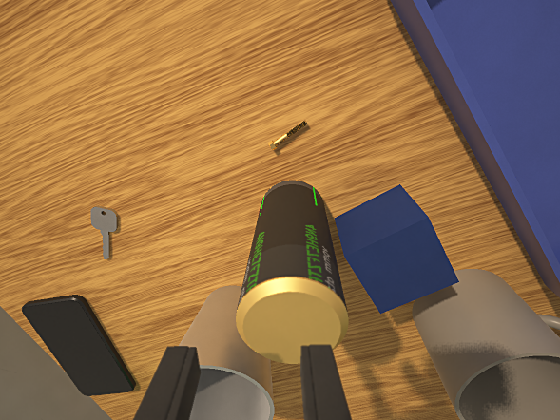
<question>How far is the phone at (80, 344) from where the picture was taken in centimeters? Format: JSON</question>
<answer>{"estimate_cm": 33.4}</answer>
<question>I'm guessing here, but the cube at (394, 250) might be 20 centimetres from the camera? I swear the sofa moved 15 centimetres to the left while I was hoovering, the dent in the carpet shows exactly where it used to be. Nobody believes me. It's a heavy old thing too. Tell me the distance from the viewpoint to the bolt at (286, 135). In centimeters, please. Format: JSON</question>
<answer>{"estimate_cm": 23.4}</answer>
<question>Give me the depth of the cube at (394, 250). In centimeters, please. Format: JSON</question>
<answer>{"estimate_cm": 21}</answer>
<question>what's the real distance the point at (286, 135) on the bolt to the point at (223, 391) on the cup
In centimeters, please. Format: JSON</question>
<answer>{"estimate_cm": 22.7}</answer>
